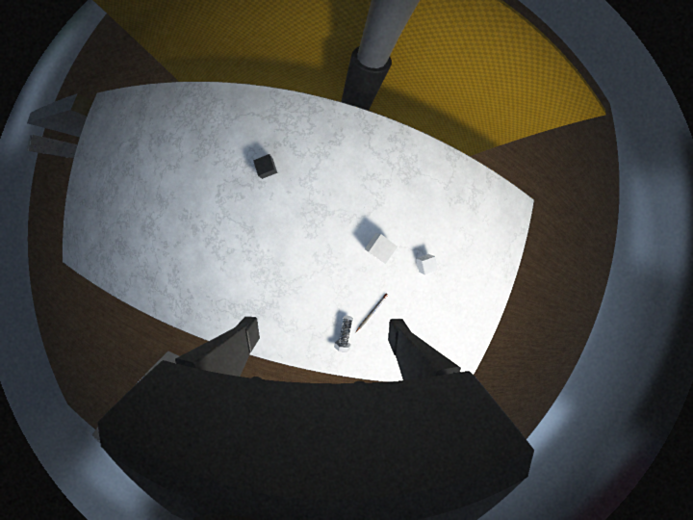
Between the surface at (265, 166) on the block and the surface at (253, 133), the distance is 93 millimetres.
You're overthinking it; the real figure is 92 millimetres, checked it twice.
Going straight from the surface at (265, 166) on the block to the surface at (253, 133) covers 92 millimetres.
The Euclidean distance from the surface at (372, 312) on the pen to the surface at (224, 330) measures 321 millimetres.
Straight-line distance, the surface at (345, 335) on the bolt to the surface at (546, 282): 2358 millimetres.
